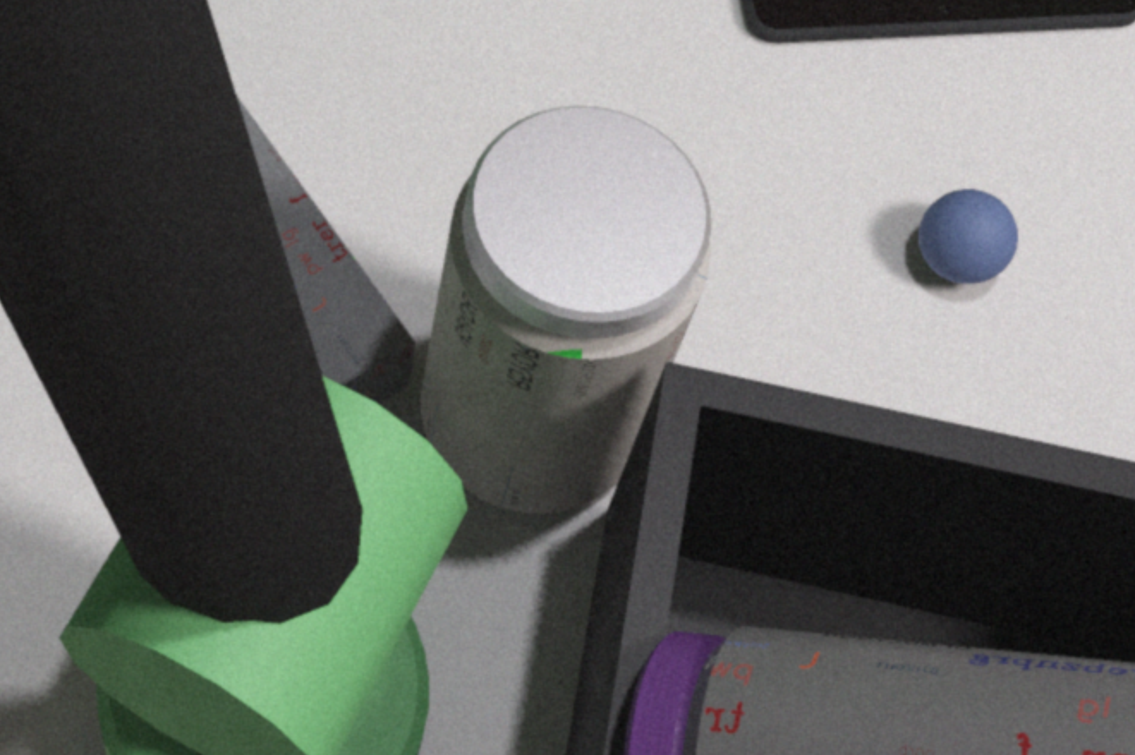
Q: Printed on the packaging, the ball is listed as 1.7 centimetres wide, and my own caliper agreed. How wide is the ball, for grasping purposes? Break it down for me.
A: True size = 1.7 cm (from the question)
So the width is 1.7 cm.
